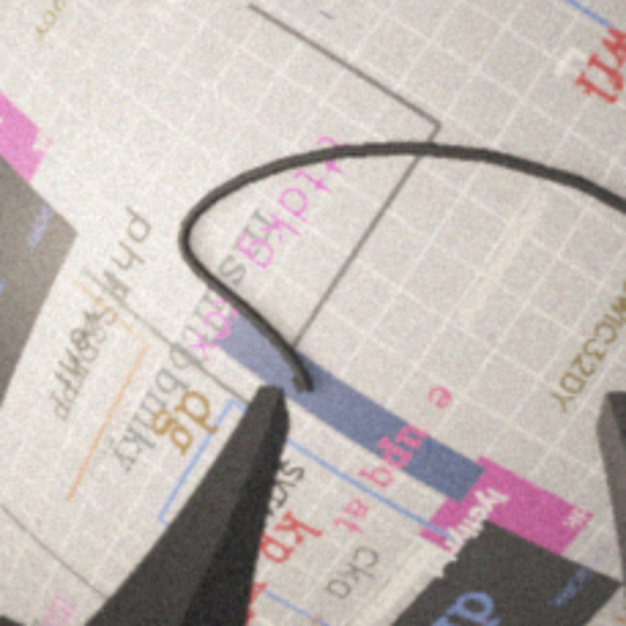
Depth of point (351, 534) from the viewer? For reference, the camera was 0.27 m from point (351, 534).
0.27 m, going by the figure you gave.

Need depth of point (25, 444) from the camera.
0.308 m from the camera.

